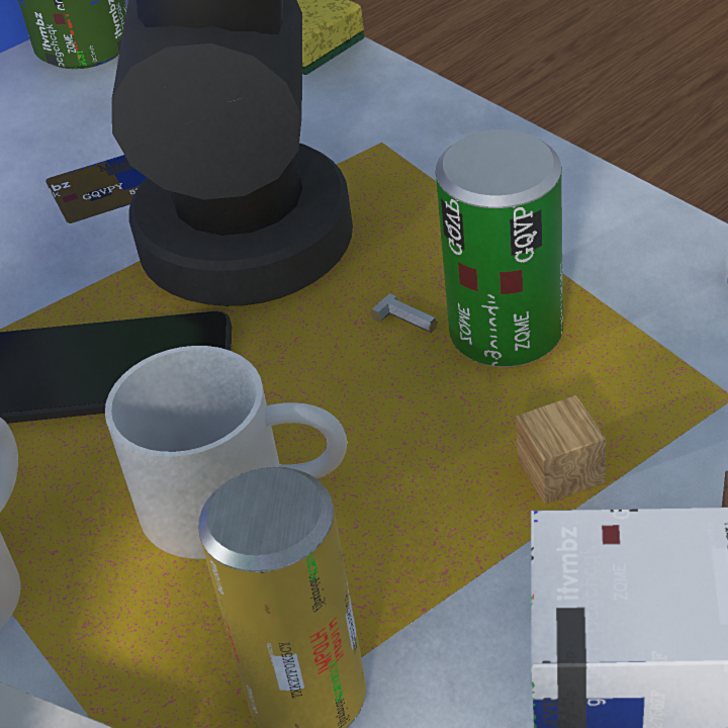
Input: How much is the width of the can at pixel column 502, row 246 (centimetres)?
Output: 6.4 cm
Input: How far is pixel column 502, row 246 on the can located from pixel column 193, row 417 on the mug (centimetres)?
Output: 18.4 cm
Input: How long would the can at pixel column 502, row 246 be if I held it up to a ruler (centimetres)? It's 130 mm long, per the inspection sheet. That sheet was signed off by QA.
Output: 13 cm
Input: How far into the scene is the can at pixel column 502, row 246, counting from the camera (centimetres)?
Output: 73.8 cm
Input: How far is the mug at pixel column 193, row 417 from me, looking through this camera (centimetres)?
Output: 73.9 cm
